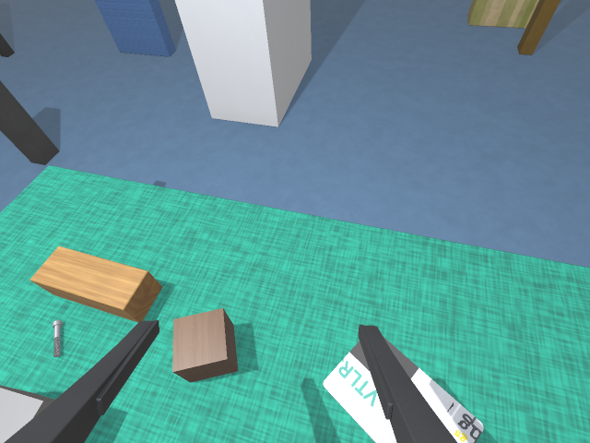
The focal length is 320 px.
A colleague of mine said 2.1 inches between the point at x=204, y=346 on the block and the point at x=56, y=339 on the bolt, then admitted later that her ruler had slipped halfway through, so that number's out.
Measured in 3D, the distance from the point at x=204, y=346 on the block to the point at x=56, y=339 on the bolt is 5 inches.
